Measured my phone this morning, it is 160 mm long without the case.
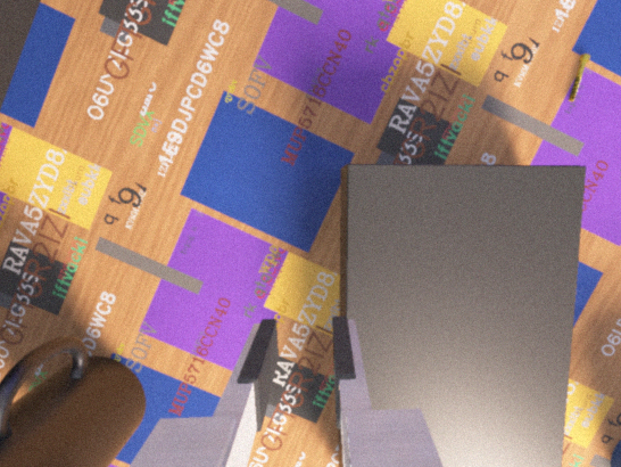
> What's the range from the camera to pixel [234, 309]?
289 mm
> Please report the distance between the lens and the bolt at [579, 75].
254 mm
